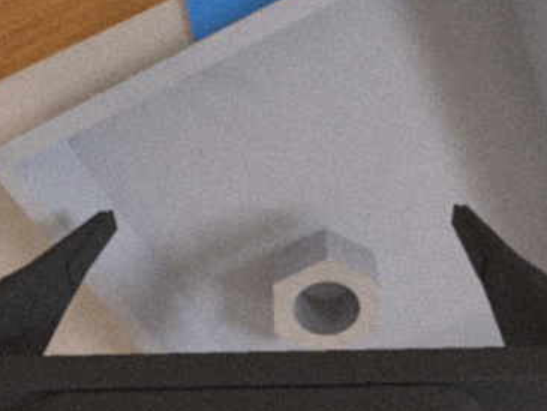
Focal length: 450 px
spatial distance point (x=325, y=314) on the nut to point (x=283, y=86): 3.6in
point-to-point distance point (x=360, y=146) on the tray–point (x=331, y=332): 2.8in
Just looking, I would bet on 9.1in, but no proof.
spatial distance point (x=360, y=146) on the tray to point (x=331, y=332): 2.8in
